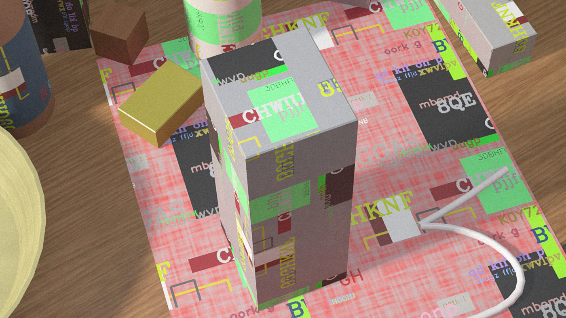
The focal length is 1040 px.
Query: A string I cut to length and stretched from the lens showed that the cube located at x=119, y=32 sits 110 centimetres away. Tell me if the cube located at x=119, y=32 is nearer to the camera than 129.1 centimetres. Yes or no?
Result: yes
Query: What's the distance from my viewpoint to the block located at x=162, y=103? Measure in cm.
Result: ~106.5 centimetres
